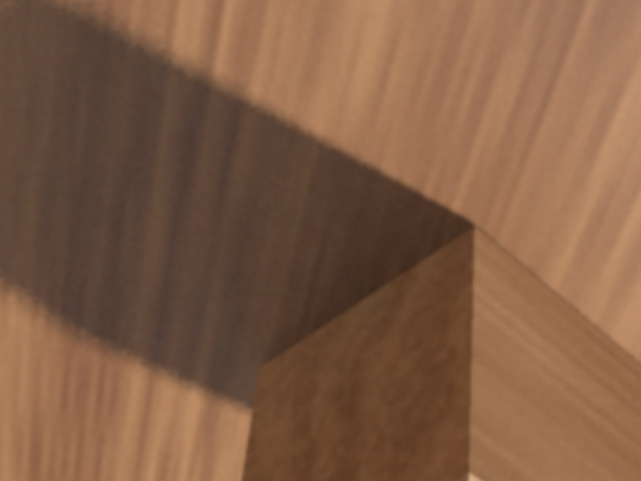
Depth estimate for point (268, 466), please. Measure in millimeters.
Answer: About 206 millimetres.
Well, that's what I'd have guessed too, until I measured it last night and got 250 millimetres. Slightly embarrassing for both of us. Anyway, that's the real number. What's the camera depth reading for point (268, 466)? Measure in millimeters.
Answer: 250 millimetres.
